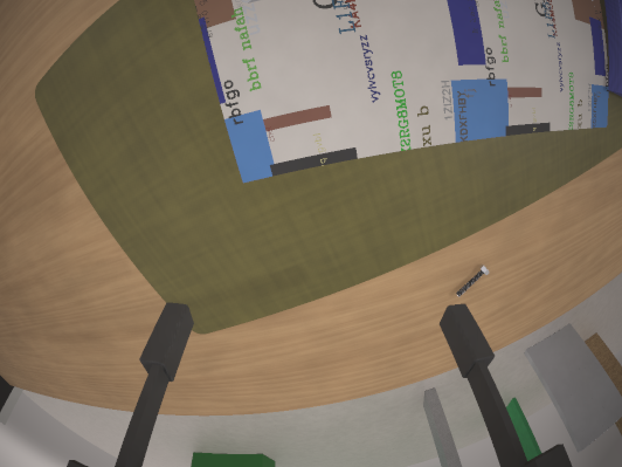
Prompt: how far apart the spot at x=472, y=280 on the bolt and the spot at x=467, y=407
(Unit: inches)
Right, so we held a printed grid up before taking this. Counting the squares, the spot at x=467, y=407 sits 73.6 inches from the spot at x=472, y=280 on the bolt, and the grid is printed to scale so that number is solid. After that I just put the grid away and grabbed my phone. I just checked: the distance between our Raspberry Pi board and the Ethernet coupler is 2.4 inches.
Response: 73.6 inches

